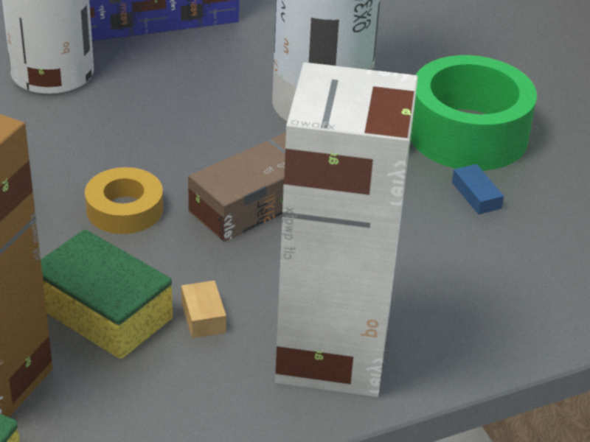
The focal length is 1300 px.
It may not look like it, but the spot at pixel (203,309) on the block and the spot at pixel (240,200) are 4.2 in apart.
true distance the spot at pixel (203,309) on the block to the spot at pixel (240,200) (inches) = 4.2
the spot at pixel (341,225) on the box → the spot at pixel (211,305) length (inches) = 6.6
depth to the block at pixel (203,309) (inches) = 36.6
